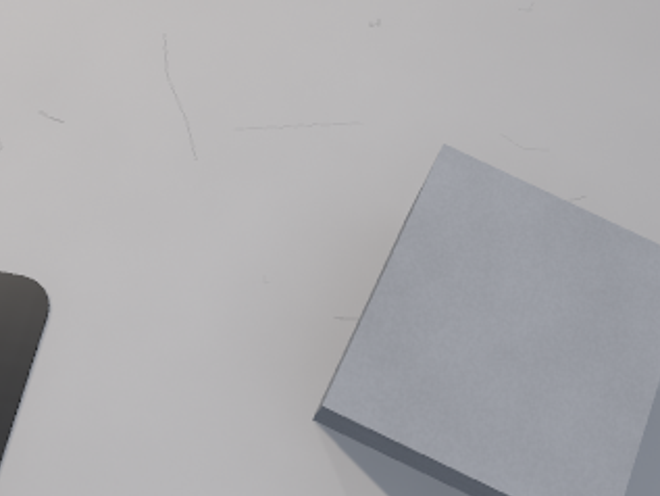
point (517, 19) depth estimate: 245 mm
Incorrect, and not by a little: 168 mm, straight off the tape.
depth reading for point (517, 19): 168 mm
